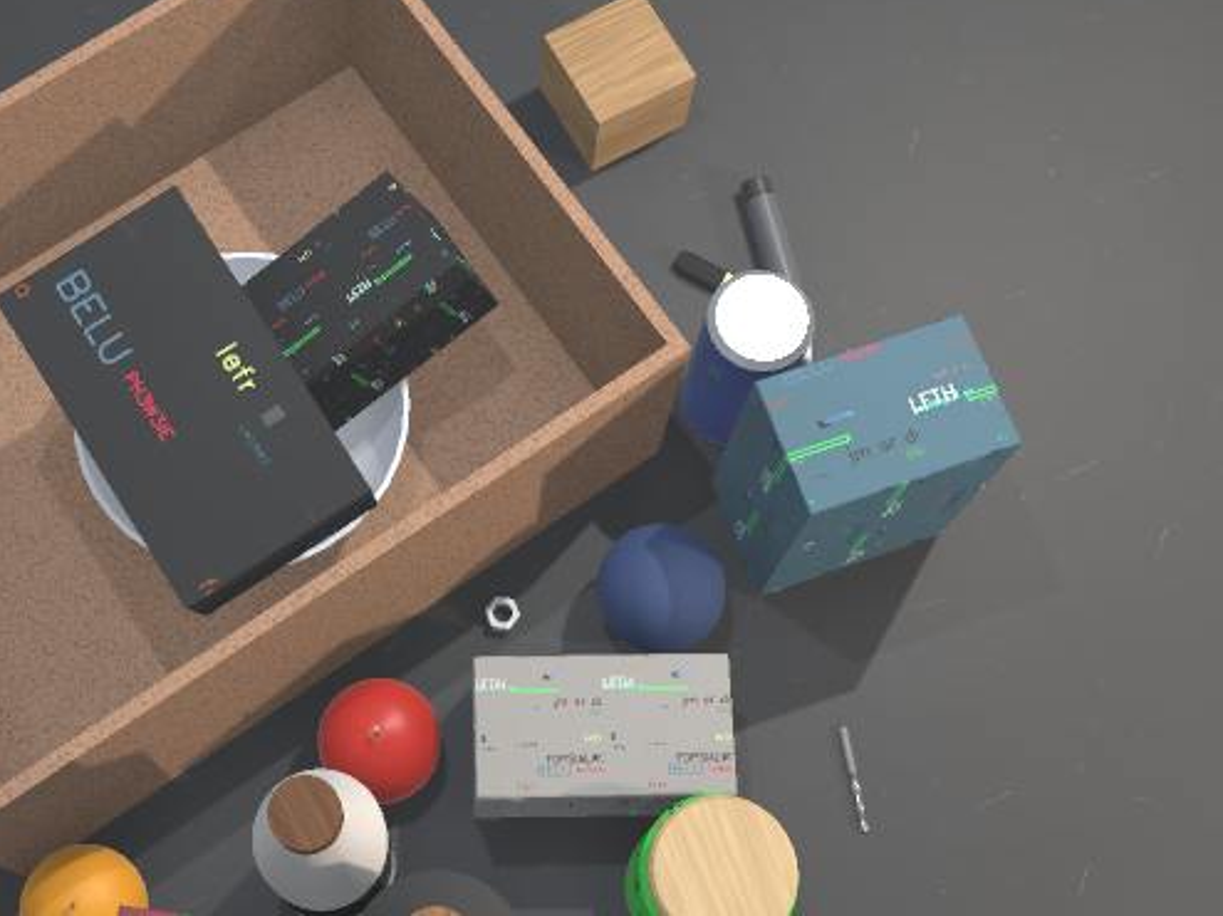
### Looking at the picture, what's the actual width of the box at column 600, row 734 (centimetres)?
roughly 8.2 cm

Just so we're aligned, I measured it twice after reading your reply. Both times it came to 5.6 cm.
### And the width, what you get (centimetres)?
5.6 cm

